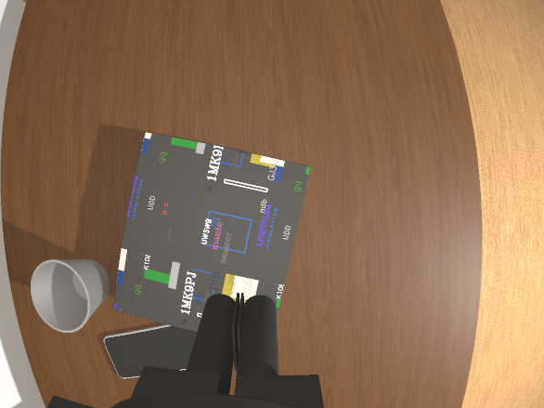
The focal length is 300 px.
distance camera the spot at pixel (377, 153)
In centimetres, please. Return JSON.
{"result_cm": 41.5}
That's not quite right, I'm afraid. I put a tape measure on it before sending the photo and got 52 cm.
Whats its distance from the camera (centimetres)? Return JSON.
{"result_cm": 52}
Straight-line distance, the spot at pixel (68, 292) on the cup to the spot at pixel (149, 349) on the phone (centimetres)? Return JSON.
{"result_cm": 18}
